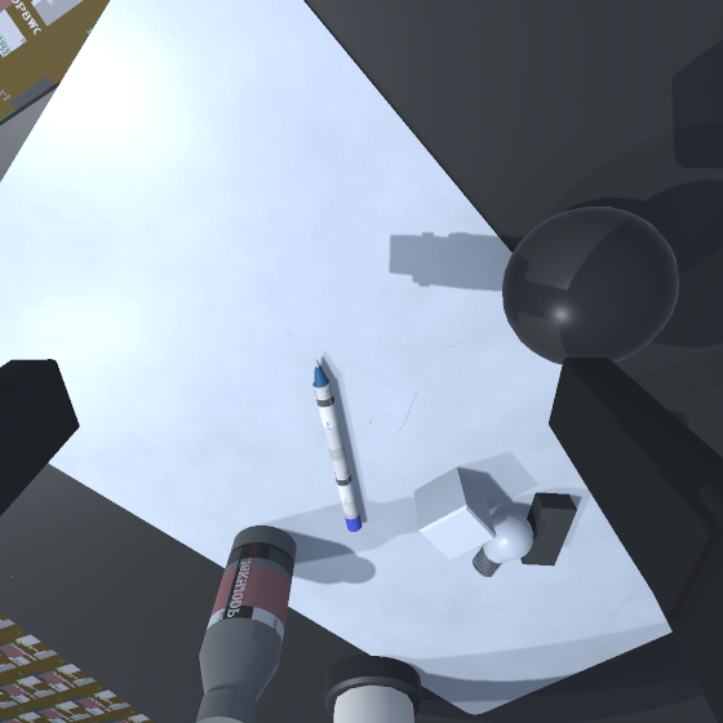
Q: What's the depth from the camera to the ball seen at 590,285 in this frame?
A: That's 17.6 cm.
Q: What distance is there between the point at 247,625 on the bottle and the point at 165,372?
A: Straight line: 15.7 cm.
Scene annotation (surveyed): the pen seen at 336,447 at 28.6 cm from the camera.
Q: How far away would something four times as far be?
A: That would be 114.4 cm.
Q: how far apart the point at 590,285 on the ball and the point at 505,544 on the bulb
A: It comes to 19.3 cm.
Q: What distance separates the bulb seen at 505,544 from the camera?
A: It's 30 cm away.
